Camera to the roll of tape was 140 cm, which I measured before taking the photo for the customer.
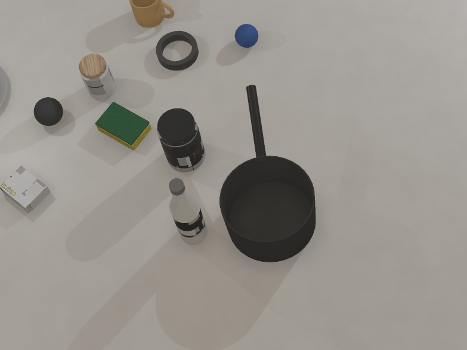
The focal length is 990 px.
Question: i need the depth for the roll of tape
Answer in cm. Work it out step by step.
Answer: Distance = 140.0 cm (as stated)
Answer: 140.0 cm
